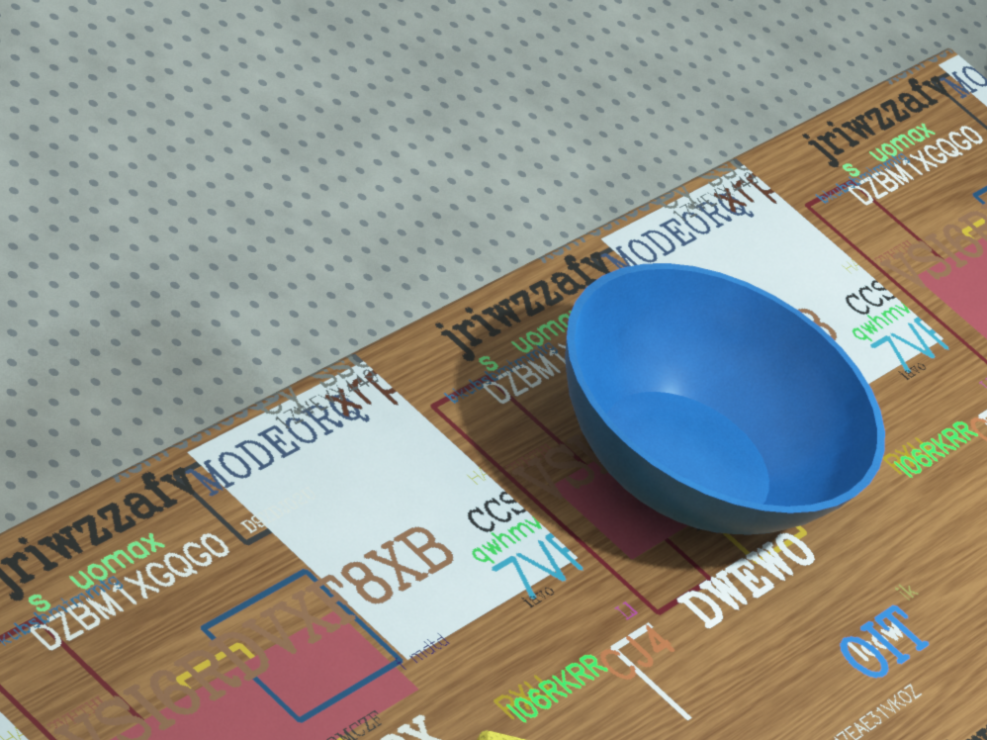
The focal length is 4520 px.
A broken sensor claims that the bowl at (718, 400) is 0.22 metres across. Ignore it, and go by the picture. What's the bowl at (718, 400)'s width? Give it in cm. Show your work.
Depth: about 157.6 cm
Opposite edges: (568, 329), (870, 481)
Size in the image = sqrt((870 - 568)^2 + (481 - 329)^2) = 338 px
Real size = depth * size in the image / focal length = 157.6 * 338 / 4520 = 11.8 cm
